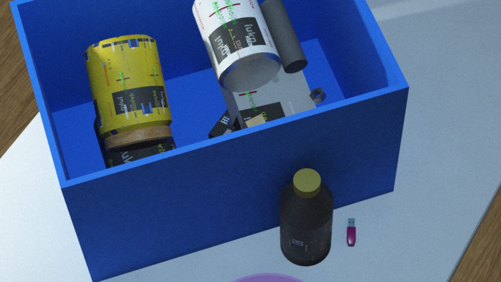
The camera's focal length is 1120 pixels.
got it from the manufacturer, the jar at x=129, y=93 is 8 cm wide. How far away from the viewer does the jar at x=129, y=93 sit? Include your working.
True span ≈ 8.0 cm (as stated)
Edges: (93, 100), (164, 85)
Apparent span = √((164 − 93)² + (100 − 85)²) = 73 px
Depth = focal length × true span ÷ apparent span = 1120 × 8.0 ÷ 73 = 122.7 cm
